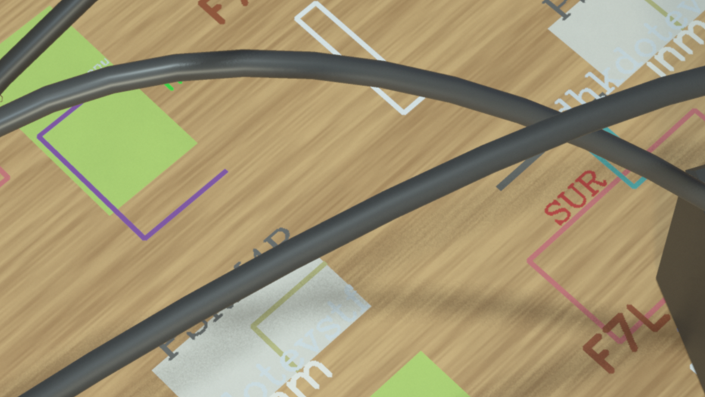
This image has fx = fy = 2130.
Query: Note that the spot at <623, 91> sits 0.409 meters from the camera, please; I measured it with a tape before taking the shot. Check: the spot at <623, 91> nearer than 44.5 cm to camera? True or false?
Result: true
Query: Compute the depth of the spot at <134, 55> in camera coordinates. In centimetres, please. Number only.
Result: 63.7
